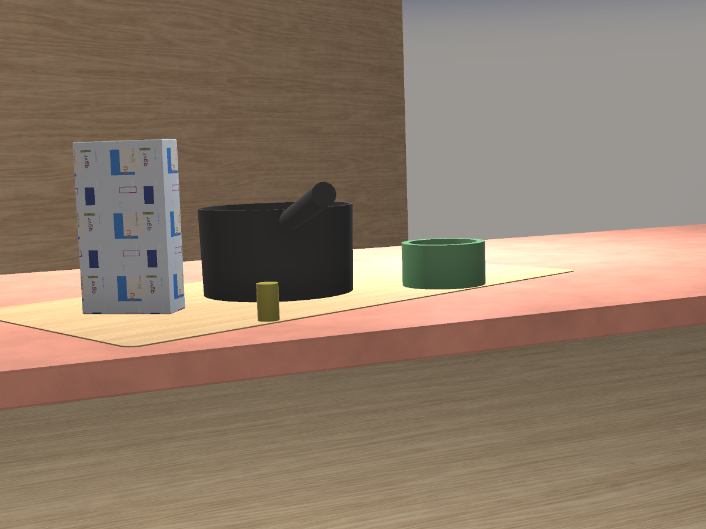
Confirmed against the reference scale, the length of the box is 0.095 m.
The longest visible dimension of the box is 0.095 m.
